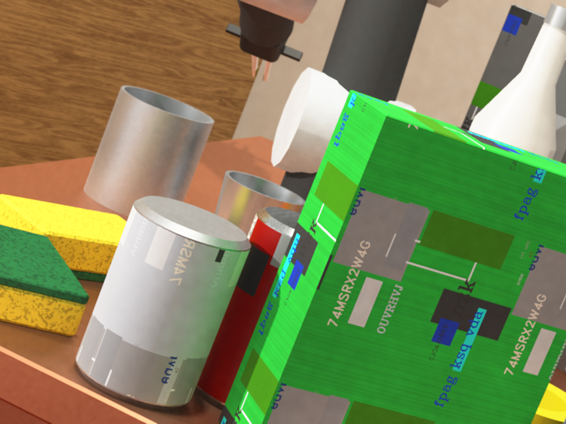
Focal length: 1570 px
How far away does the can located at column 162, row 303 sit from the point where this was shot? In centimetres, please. The can located at column 162, row 303 sits about 90.3 centimeters away.
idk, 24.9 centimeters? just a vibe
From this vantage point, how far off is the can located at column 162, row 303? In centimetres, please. Roughly 90.3 centimeters.
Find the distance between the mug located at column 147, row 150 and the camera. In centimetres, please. 134.5 centimeters, roughly.
